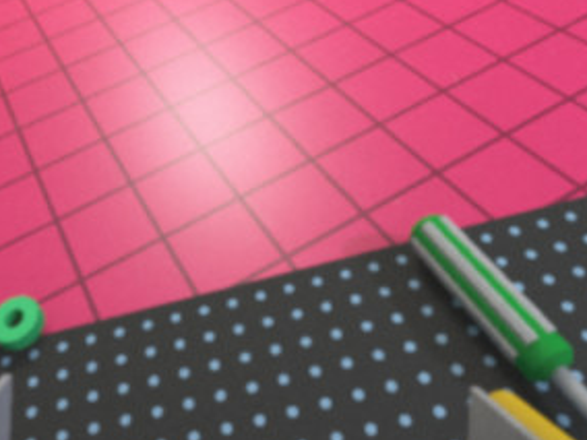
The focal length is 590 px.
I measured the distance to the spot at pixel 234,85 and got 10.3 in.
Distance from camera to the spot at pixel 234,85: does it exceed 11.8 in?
no
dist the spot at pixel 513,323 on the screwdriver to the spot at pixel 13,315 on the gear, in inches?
approx. 6 in
